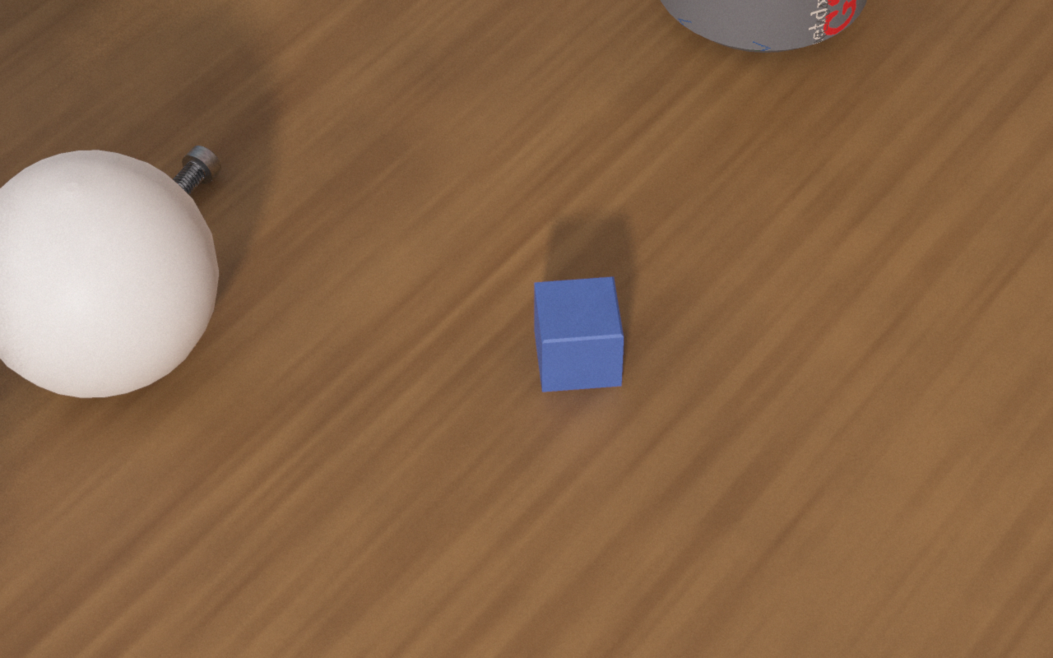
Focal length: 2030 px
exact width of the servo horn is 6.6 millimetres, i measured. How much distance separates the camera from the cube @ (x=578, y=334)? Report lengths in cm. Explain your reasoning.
True size ~ 2.0 cm
Edge pixels: (536, 337), (622, 330)
Apparent size = sqrt((622 - 536)**2 + (337 - 330)**2) = 86 px
Depth = focal length * true size / apparent size = 2030 * 2.0 / 86 = 47.2 cm
